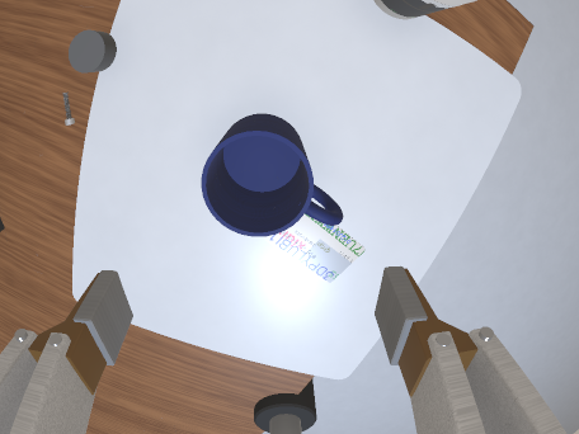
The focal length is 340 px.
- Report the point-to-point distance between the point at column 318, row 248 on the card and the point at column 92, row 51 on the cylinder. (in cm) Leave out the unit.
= 26.5
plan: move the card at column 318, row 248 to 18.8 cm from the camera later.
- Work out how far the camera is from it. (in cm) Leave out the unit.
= 31.8
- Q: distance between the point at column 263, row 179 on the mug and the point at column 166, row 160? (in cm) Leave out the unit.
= 8.6
